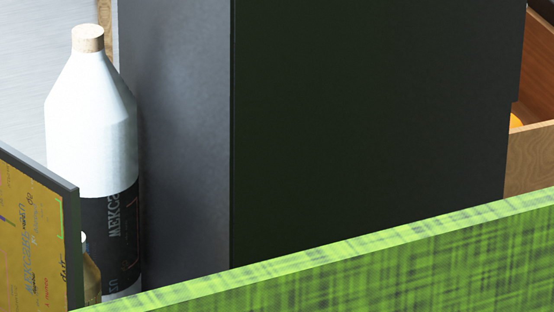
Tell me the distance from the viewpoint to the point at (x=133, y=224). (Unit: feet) 6.2 ft
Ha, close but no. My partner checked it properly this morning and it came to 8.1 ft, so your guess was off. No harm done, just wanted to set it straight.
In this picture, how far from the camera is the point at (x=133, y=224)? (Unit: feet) 8.1 ft
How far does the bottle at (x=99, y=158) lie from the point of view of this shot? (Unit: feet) 7.8 ft
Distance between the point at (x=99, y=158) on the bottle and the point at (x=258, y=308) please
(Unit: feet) 2.5 ft
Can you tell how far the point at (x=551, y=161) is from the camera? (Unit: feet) 7.7 ft
